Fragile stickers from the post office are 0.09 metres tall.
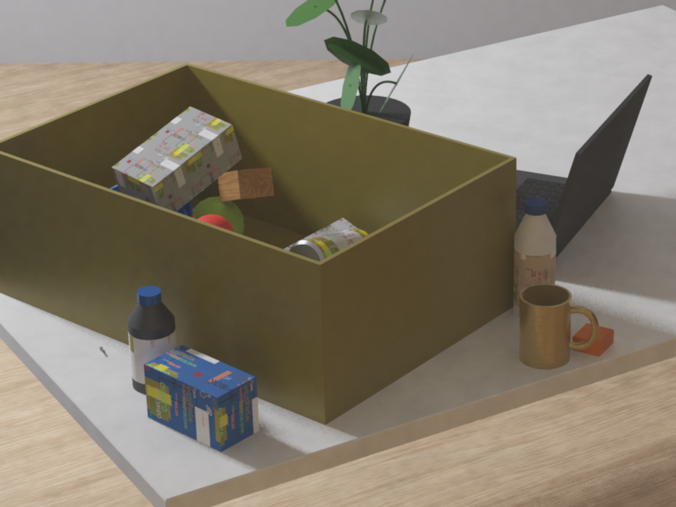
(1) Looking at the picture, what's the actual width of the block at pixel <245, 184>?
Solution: roughly 0.04 metres
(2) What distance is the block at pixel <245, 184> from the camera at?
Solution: roughly 2.9 metres
